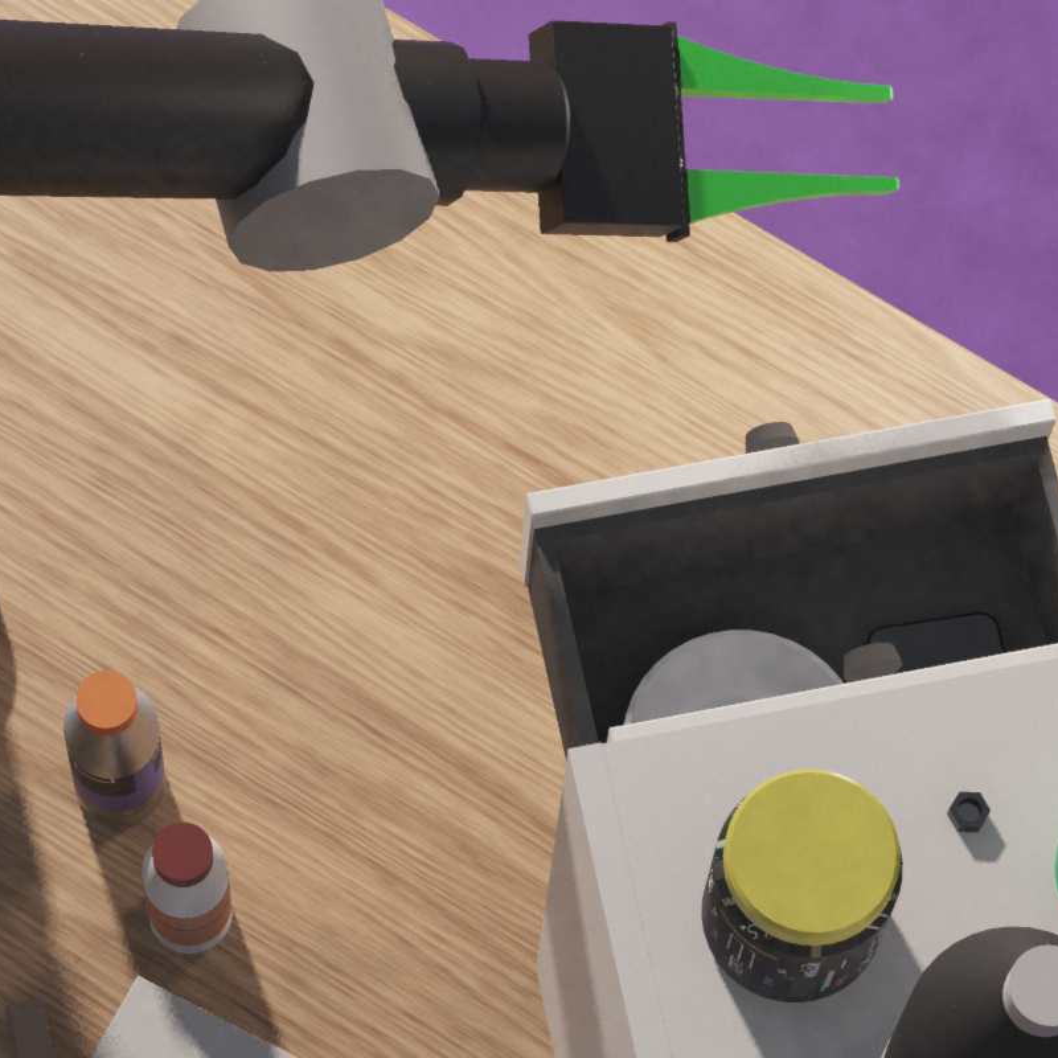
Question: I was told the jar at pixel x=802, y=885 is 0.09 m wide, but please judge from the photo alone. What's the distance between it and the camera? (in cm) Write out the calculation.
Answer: True size ≈ 7.8 cm
Endpoints: (714, 850), (888, 920)
Size in the image = √((888 - 714)² + (920 - 850)²) = 188 px
Focal length ≈ 4370 px
Depth = focal length × true size / size in the image = 4370 × 7.8 / 188 = 181.3 cm
